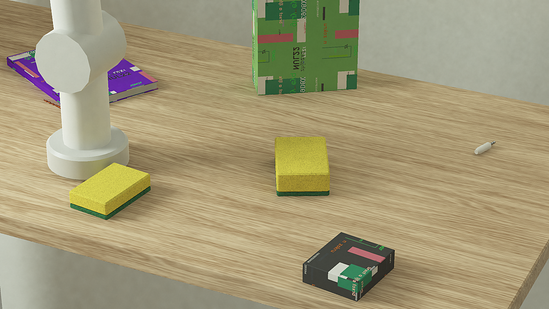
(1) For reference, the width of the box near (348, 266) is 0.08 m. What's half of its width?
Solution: 0.04 m.
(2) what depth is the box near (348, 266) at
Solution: About 1.58 m.
